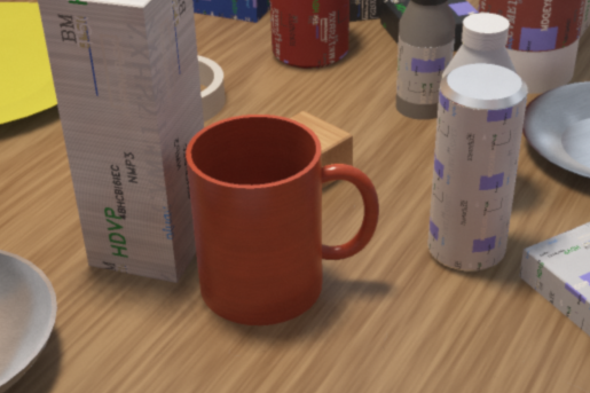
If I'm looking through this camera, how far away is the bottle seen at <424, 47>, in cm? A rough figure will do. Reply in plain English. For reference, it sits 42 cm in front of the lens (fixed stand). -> No need to estimate: it's 42 cm.
